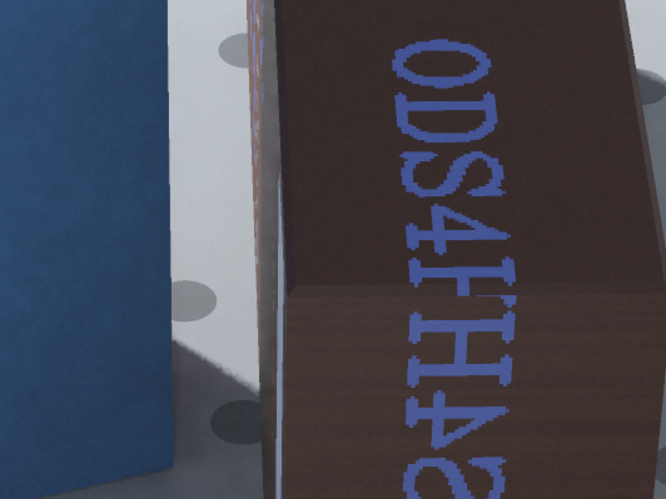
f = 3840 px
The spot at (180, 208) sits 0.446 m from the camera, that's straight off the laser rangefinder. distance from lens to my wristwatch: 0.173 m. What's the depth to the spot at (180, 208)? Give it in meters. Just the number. 0.446
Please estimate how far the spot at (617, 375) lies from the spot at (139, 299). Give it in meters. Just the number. 0.092
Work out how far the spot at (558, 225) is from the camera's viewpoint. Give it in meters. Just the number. 0.313
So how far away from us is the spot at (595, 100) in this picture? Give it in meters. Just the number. 0.327
